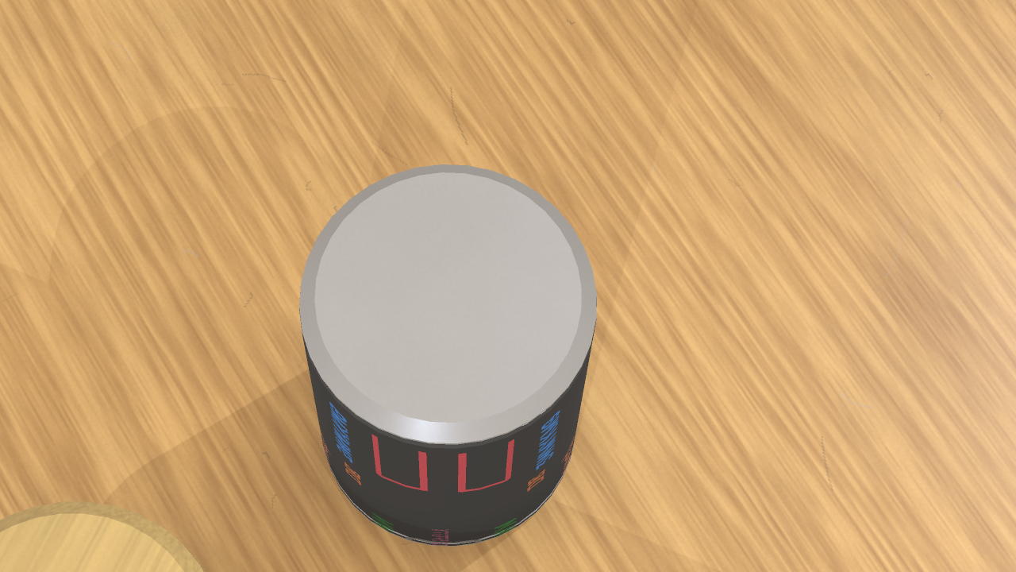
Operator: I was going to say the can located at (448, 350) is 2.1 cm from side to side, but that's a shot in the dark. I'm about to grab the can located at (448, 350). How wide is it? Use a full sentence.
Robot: For the can located at (448, 350), the width is 7.2 cm.
